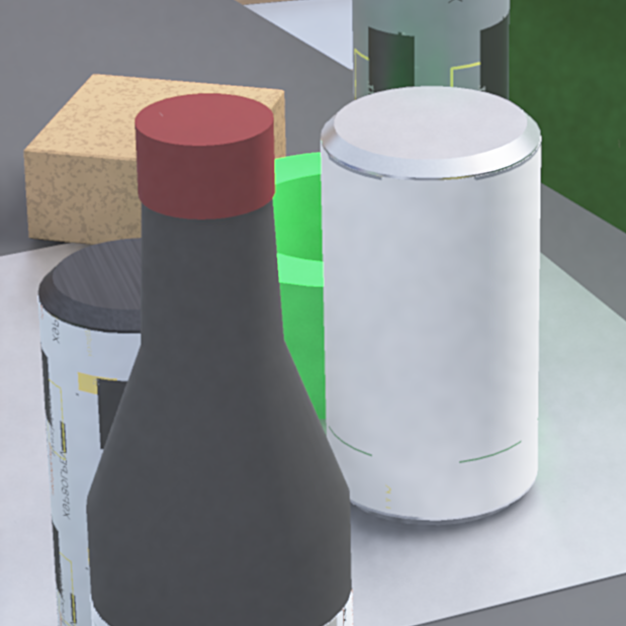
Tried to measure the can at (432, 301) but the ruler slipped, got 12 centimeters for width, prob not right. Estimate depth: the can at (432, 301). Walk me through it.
Real size ≈ 6.5 cm
Edge pixels: (324, 305), (538, 305)
Apparent size = 538 − 324 = 214 px
Focal length ≈ 3320 px
Depth = focal length × real size / apparent size = 3320 × 6.5 / 214 = 100.8 cm
